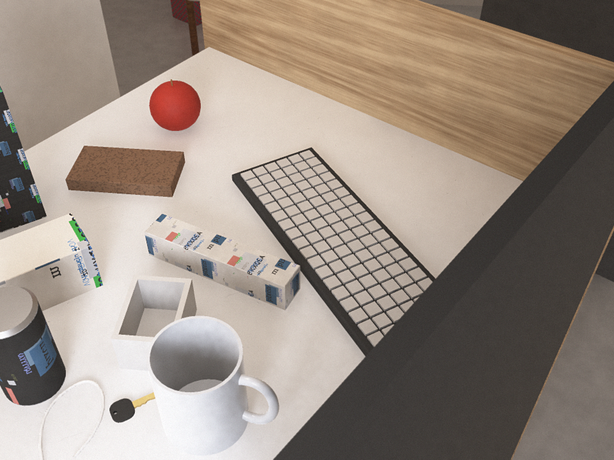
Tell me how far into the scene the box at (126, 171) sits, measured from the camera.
Close to 95 cm.
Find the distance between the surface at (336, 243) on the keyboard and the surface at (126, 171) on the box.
Roughly 32.2 cm.
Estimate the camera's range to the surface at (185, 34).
It's roughly 310.8 cm from the lens.
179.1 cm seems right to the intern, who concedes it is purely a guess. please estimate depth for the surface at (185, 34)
Roughly 310.8 cm.
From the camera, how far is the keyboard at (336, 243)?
Looks like 85.5 cm.
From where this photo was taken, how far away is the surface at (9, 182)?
84.9 cm or so.
